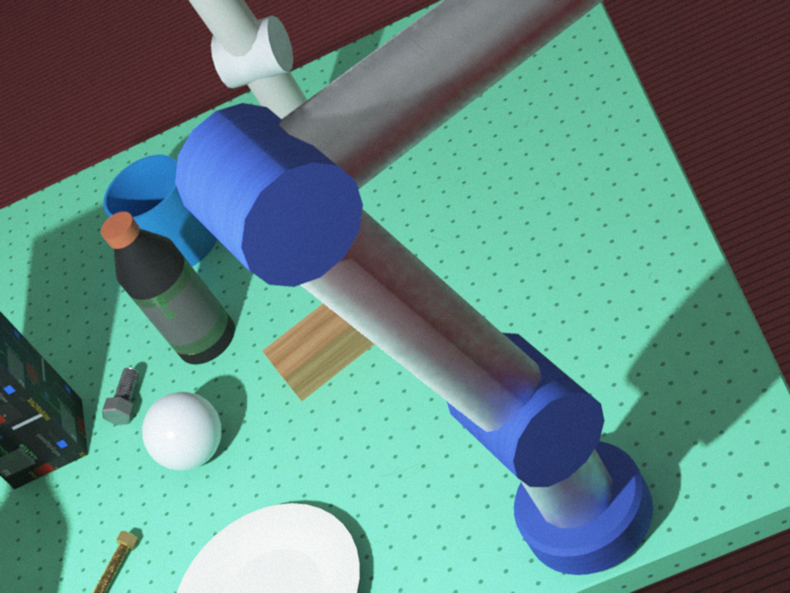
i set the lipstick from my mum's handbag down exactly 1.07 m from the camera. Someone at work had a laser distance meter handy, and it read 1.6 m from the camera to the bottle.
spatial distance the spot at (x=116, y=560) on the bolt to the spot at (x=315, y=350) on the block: 0.27 m
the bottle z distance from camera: 1.6 m
